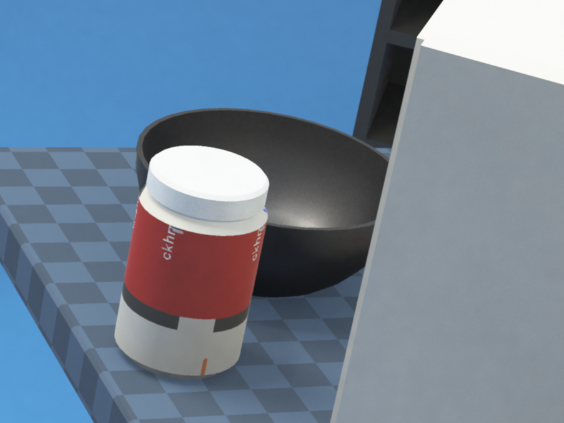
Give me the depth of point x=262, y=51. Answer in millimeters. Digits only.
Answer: 3625
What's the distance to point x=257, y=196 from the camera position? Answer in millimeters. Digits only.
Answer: 1172
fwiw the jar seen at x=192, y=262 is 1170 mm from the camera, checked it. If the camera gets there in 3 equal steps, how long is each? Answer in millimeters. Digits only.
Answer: 390
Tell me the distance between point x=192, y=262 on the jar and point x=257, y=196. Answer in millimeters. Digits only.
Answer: 46
